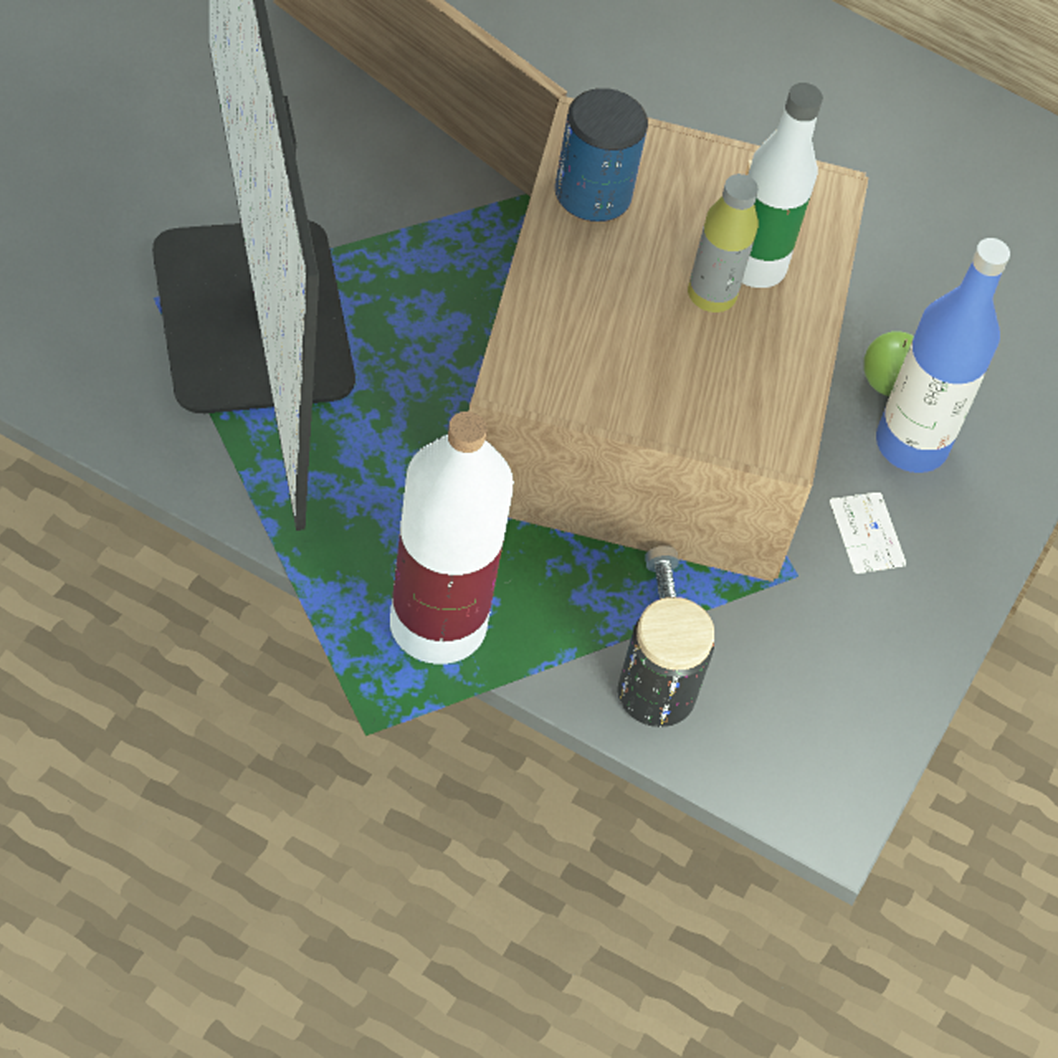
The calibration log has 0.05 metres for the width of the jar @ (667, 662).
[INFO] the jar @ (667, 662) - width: 0.05 metres.
